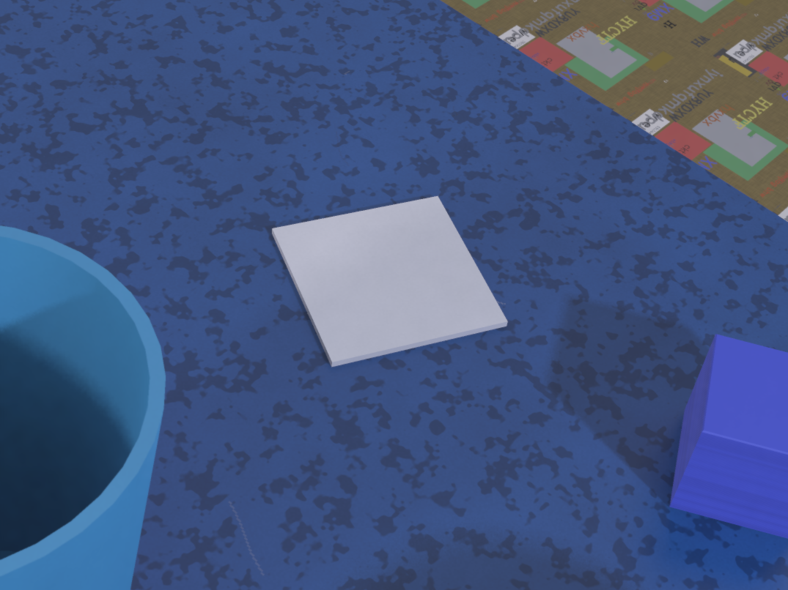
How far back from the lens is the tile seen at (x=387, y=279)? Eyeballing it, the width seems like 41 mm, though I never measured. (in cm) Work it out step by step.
Real size: about 5.6 cm
Opposite edges: (300, 298), (471, 258)
Size in the image = sqrt((471 - 300)^2 + (298 - 258)^2) = 176 px
Focal length: about 1450 px
Depth = focal length * real size / size in the image = 1450 * 5.6 / 176 = 46.1 cm
